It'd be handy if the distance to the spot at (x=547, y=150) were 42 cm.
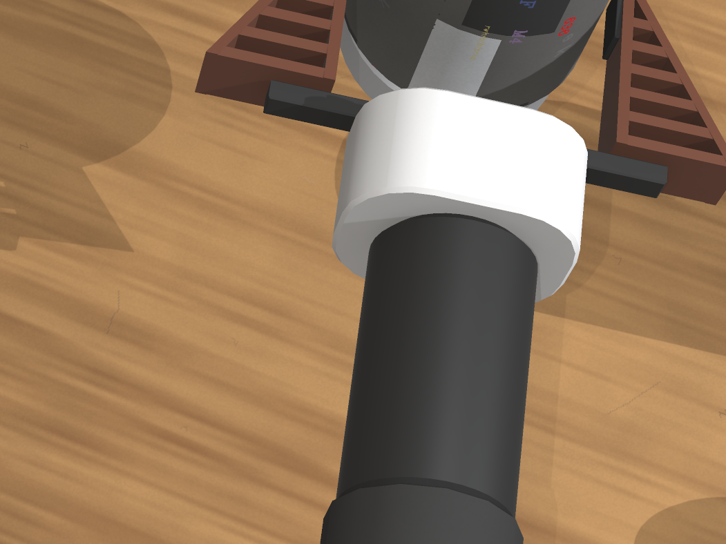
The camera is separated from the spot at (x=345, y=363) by 74.9 cm.
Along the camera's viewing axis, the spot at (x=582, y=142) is 62.2 cm out.
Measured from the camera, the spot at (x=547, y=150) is 60.9 cm away.
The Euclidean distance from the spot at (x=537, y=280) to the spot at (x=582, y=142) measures 3.8 cm.
